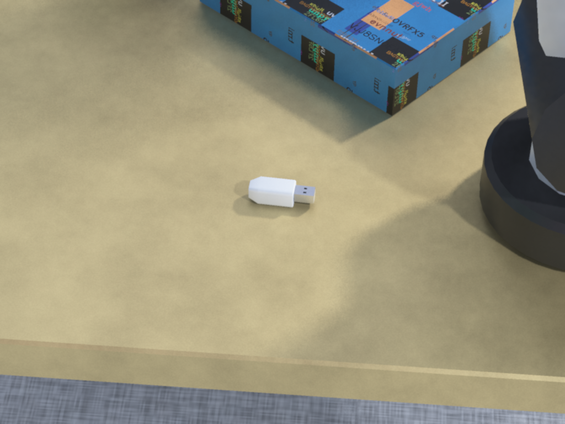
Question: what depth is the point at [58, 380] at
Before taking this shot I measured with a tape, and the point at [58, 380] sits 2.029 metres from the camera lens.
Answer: 2.029 metres

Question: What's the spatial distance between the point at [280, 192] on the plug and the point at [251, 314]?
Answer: Approximately 0.09 metres

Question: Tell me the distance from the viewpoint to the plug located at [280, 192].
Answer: Approximately 0.997 metres

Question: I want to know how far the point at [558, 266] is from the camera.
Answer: Approximately 0.966 metres

